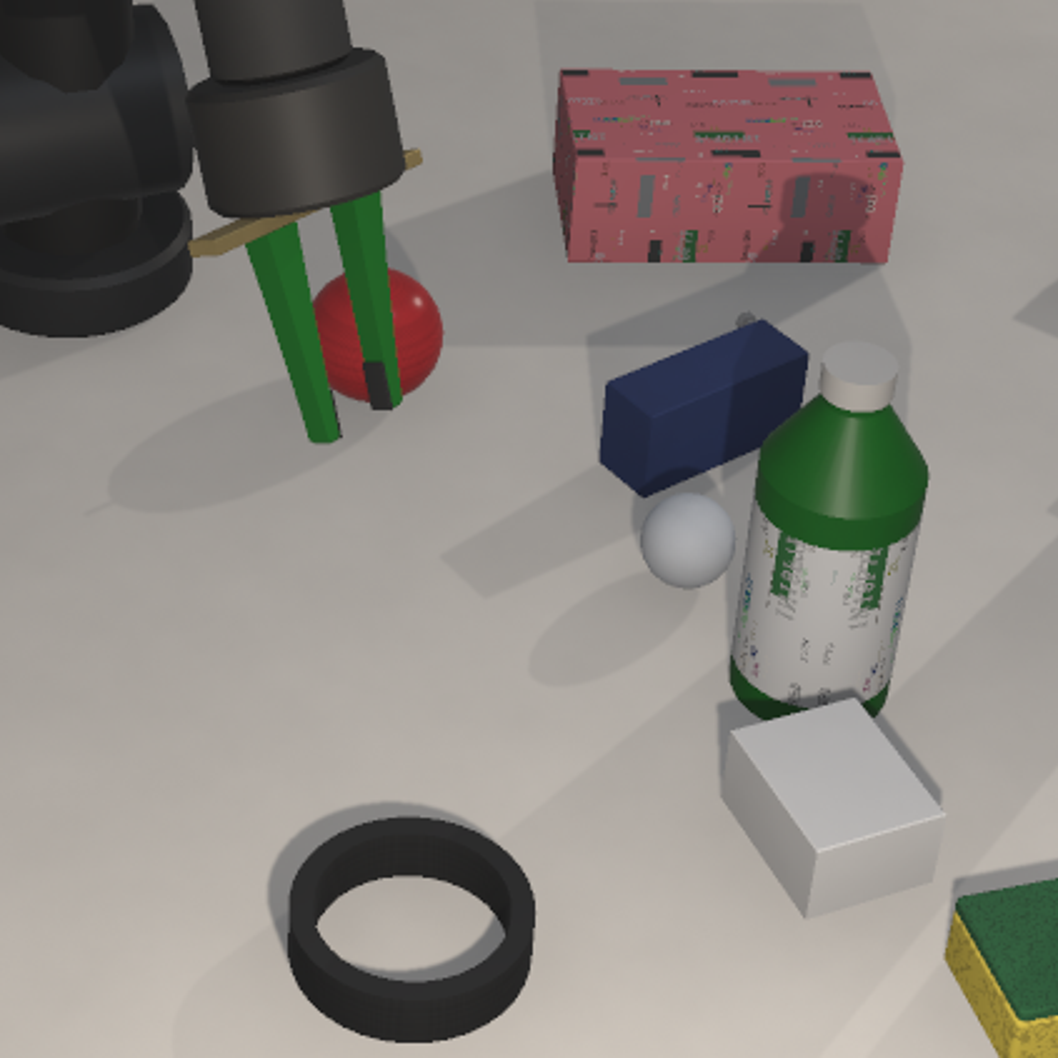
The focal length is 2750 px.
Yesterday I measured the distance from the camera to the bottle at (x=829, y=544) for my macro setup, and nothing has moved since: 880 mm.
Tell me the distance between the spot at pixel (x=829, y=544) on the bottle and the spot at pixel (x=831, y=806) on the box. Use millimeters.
It comes to 84 mm.
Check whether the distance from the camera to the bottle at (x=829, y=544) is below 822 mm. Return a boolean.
False
